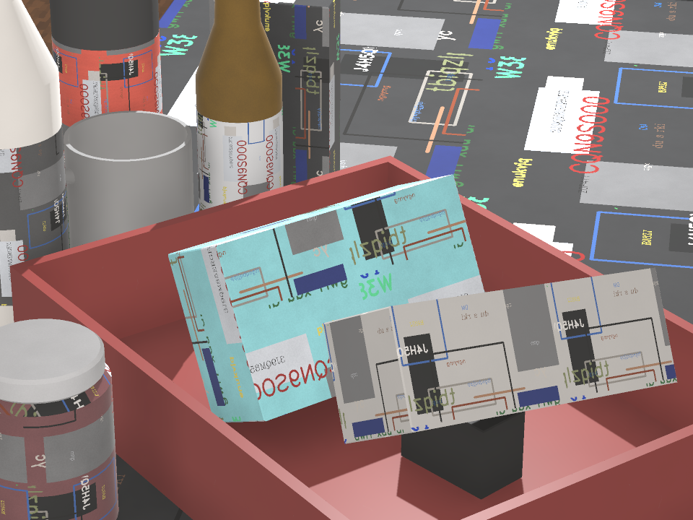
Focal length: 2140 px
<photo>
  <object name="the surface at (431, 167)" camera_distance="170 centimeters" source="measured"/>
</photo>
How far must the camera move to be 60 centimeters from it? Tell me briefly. That would be 110 centimeters.
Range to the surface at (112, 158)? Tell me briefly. The z-distance from the camera to the surface at (112, 158) is 153.6 centimeters.
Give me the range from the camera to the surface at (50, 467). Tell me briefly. The camera is separated from the surface at (50, 467) by 118.6 centimeters.
